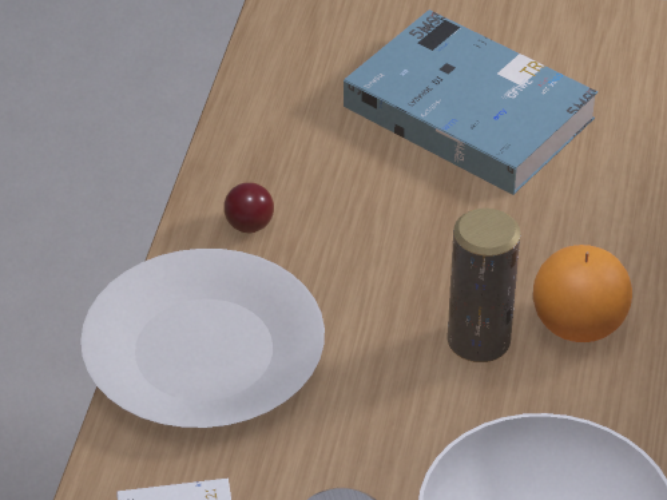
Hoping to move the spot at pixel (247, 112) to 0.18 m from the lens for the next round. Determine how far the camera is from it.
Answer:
around 1.94 m
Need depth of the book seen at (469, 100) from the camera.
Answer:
around 1.9 m
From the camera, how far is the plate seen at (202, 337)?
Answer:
around 1.73 m
